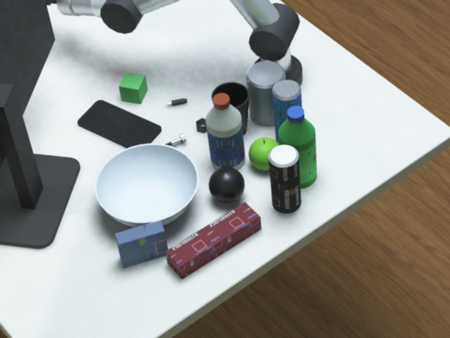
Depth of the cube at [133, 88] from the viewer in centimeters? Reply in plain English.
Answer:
246 cm, roughly.
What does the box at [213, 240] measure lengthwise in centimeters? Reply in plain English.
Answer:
About 18 cm, I think.
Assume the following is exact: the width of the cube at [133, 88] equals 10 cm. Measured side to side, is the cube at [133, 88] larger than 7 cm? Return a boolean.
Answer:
true
